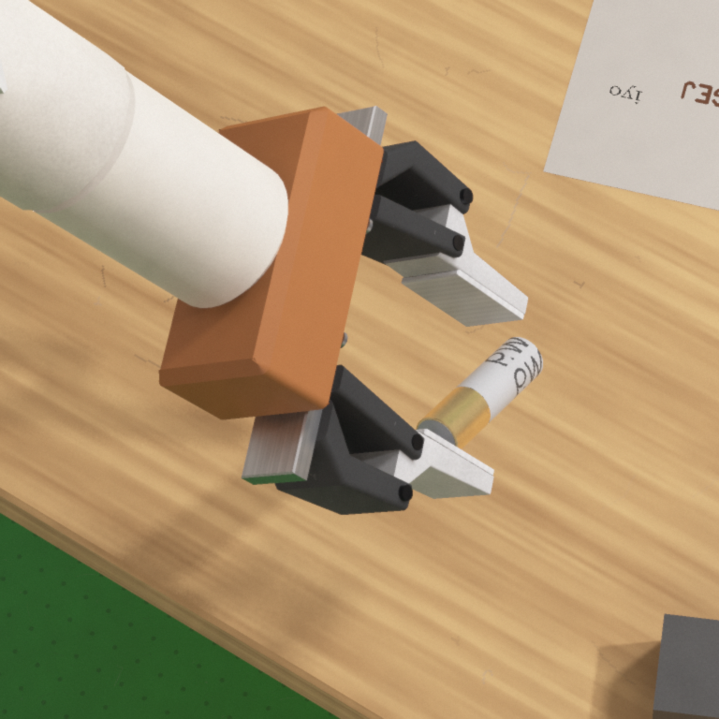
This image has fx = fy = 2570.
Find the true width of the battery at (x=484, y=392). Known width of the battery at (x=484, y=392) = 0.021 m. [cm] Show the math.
Real size ~ 2.1 cm (from the question)
There's nothing to calculate: the width is 2.1 cm.
